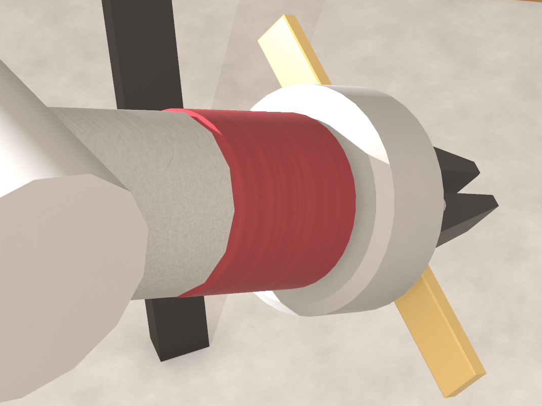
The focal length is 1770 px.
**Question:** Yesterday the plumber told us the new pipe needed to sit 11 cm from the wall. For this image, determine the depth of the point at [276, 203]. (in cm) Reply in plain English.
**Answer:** I'd say 46.2 cm.

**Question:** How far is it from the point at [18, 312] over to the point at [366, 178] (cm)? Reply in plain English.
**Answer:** 12.7 cm or so.

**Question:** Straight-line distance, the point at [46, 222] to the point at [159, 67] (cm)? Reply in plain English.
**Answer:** ~125.9 cm

